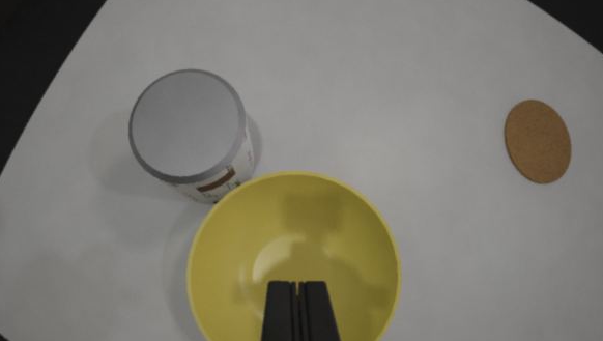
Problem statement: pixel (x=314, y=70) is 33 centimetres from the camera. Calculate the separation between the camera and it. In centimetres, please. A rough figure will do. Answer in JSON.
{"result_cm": 33}
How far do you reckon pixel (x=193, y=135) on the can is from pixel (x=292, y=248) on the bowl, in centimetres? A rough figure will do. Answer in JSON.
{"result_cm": 13}
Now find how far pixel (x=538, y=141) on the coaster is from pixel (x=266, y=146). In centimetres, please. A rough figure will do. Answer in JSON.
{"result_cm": 24}
